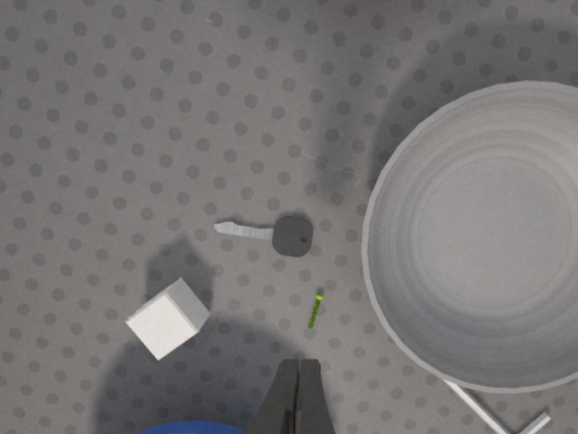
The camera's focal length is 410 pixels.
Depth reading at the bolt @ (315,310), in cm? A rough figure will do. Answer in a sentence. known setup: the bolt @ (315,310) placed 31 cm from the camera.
You said it's 31 cm.
